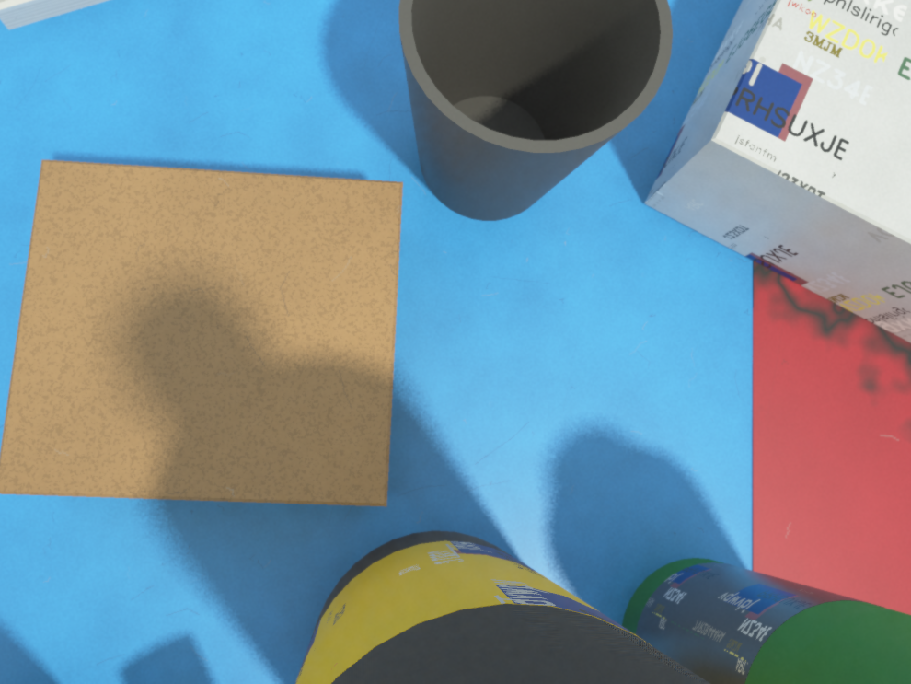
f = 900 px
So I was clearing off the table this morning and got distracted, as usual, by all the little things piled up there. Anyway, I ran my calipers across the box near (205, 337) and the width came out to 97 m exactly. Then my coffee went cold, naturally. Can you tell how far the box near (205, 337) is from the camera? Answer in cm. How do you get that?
97 m can't be right, so I'll go by the picture.
True span ≈ 9.7 cm
Edge pixels: (18, 326), (394, 345)
Apparent span = √((394 - 18)² + (345 - 326)²) = 376 px
Distance = focal length · true span / apparent span = 900 · 9.7 / 376 = 23.2 cm
